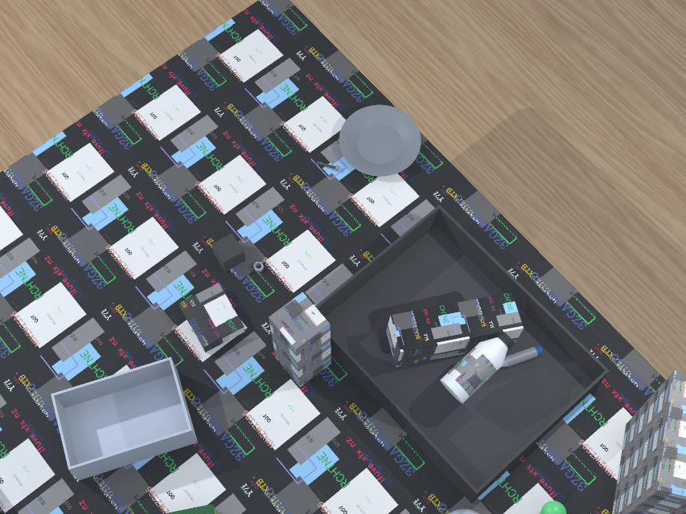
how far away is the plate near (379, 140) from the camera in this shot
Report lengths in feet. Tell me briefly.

6.7 ft, roughly.

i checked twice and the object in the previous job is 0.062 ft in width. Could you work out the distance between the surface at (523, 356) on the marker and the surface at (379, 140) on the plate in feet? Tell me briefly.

Just about 1.6 ft.

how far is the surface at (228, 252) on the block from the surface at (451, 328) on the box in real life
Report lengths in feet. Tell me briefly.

Roughly 1.3 ft.

